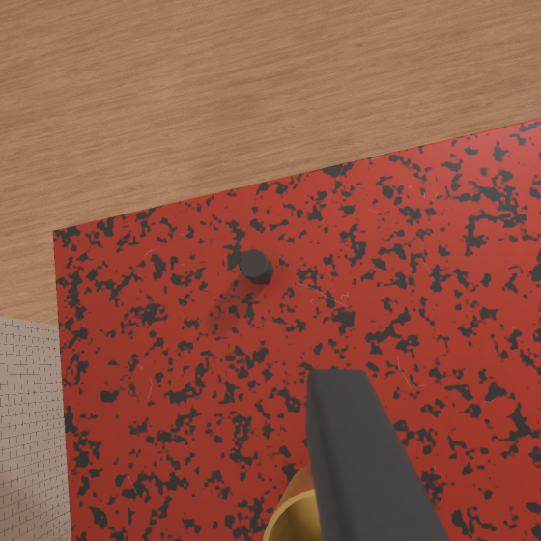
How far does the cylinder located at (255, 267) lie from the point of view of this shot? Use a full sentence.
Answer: The cylinder located at (255, 267) has a depth from the camera of 14.1 in.
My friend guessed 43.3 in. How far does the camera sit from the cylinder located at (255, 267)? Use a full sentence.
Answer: The camera sees the cylinder located at (255, 267) at a depth of 14.1 in.
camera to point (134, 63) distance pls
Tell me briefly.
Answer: Point (134, 63) sits 60.2 in from the camera.
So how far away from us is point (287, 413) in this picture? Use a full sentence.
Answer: Seen from the camera, point (287, 413) lies at a depth of 14.2 in.
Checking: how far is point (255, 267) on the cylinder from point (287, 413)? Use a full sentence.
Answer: The Euclidean distance from point (255, 267) on the cylinder to point (287, 413) measures 4.6 in.
